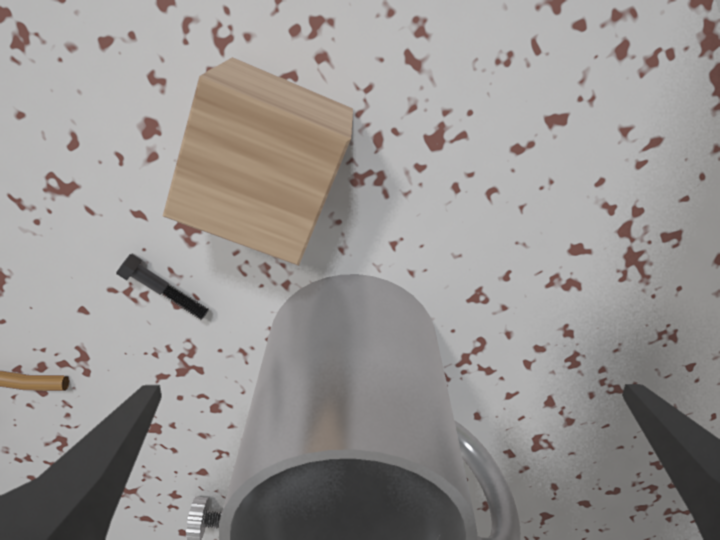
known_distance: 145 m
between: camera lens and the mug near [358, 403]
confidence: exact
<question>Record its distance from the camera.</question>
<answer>I think there's been a mix-up: it looks like 145 mm, not 145 m.</answer>
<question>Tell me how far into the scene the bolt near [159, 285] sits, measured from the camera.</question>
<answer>204 mm.</answer>
